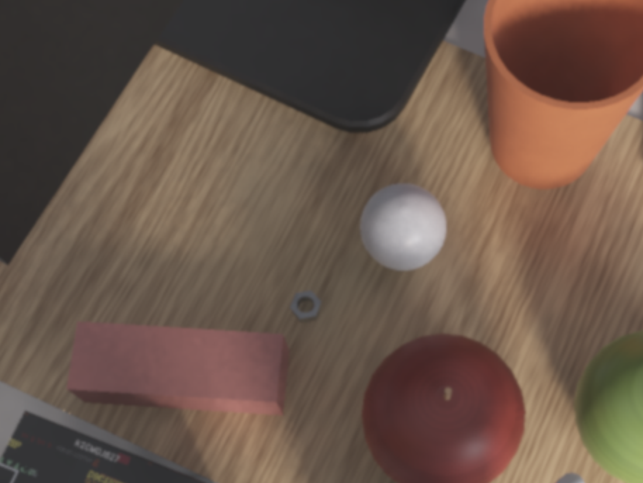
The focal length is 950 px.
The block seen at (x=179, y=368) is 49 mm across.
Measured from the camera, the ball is 590 mm away.
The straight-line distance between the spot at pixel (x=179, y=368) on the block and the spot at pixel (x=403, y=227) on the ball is 163 mm.
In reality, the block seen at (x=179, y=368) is 49 mm wide.
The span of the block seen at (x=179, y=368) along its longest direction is 133 mm.
